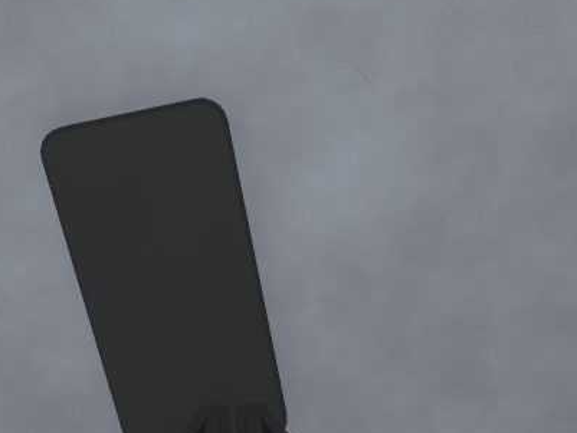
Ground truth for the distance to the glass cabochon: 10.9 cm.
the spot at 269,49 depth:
19.6 cm.
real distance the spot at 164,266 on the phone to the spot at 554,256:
15.3 cm.
